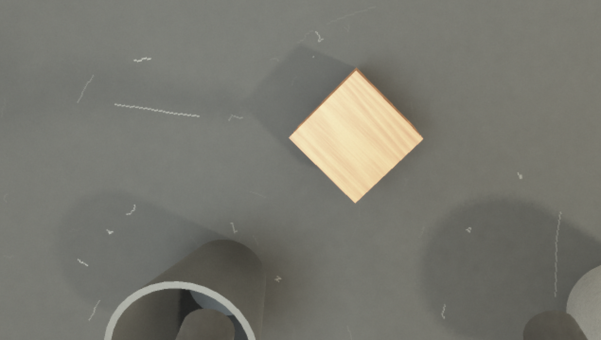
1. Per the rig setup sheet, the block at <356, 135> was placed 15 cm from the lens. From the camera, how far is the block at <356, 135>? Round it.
15 cm.
